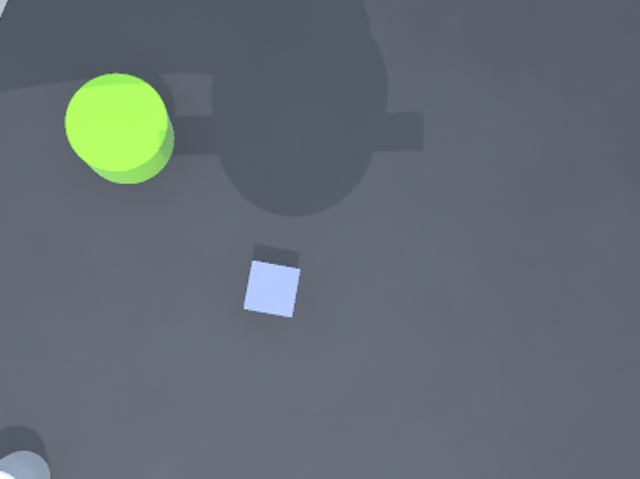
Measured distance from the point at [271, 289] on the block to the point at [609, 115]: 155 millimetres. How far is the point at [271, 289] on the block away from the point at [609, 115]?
155 millimetres

